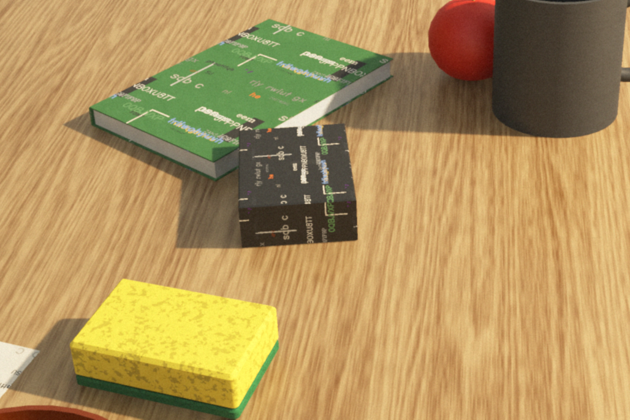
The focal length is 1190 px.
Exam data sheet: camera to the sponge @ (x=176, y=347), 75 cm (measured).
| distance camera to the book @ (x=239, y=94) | 108 cm |
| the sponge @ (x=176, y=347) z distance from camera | 75 cm |
